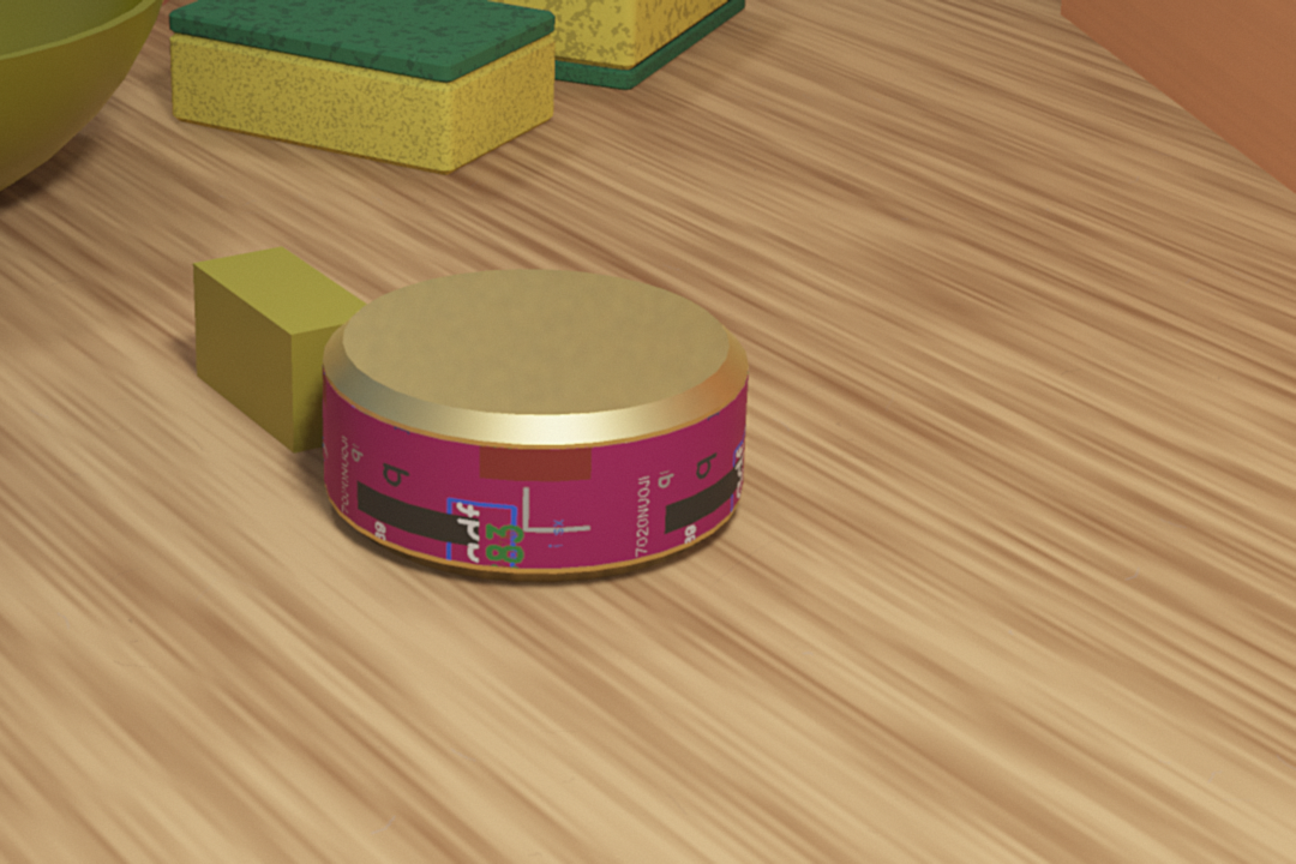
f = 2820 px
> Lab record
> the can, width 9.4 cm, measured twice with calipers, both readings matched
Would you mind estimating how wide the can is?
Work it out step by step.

Real size = 9.4 cm (from the question)
Answer: 9.4 cm
